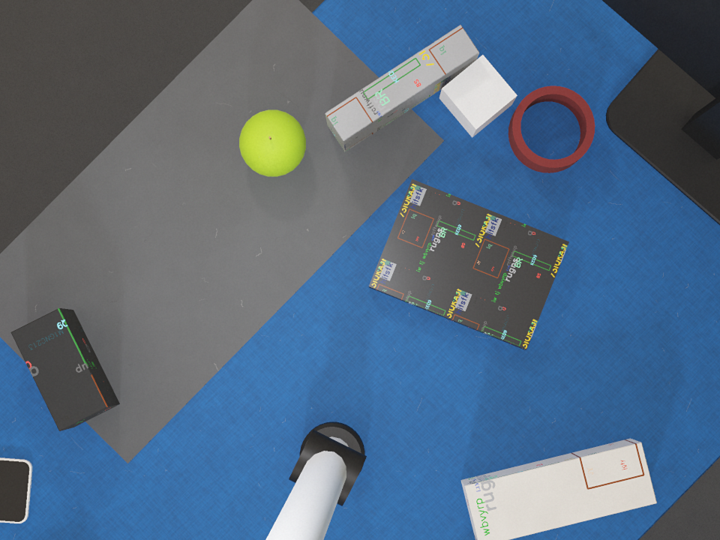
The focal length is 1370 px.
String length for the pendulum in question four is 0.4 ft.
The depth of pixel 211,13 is 8.3 ft.
